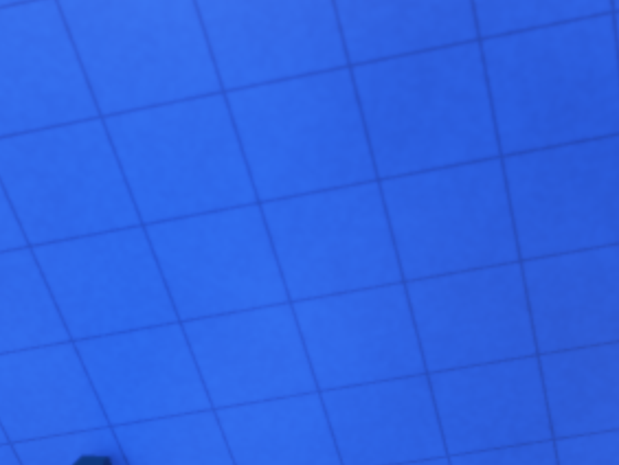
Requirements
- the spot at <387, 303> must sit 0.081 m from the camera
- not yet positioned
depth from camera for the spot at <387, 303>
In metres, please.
0.097

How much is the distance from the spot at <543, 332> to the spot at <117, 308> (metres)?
0.039

